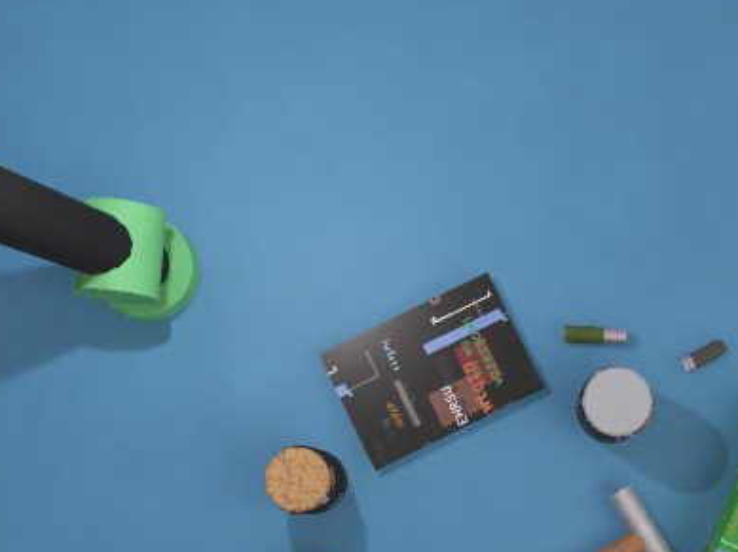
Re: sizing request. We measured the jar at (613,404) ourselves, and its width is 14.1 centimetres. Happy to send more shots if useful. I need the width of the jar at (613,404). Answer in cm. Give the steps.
Physical size ≈ 14.1 cm (given)
There's nothing to calculate: the width is 14.1 cm.
